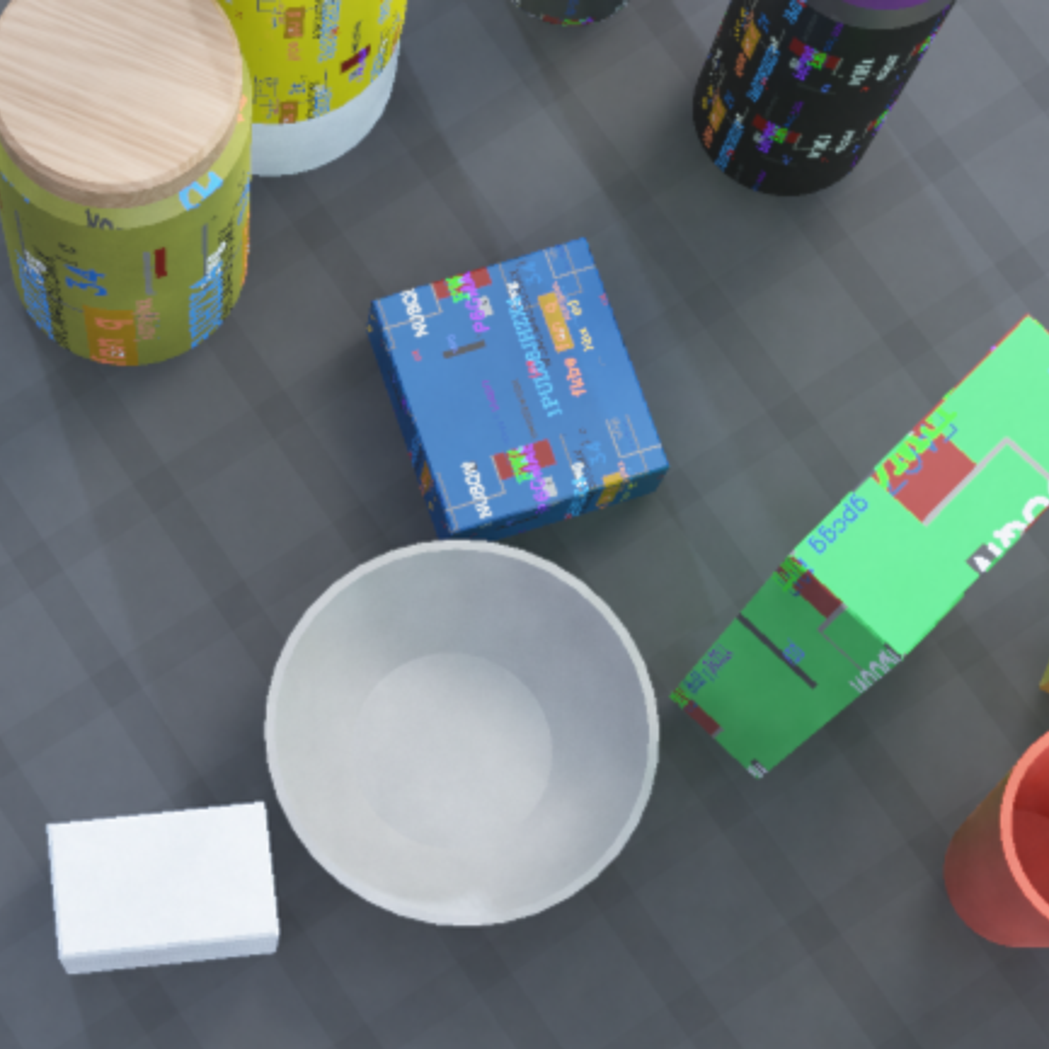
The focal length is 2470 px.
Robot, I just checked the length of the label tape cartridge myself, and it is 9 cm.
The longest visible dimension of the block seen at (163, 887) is 7 cm.
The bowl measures 12 cm across.
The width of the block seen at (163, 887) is 5 cm.
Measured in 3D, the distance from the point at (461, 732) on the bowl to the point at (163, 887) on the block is 12 cm.
